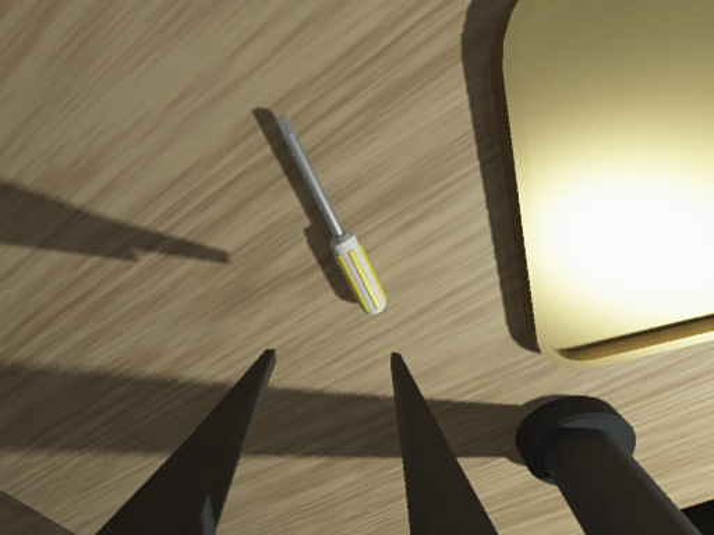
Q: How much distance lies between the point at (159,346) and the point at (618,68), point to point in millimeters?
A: 351 millimeters.
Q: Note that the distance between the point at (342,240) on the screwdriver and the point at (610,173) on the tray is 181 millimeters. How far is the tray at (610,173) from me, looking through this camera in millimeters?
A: 191 millimeters.
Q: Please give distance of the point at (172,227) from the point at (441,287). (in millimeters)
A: 205 millimeters.
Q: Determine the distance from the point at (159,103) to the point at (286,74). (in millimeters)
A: 82 millimeters.
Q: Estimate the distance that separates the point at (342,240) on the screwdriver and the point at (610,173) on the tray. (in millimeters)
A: 181 millimeters.
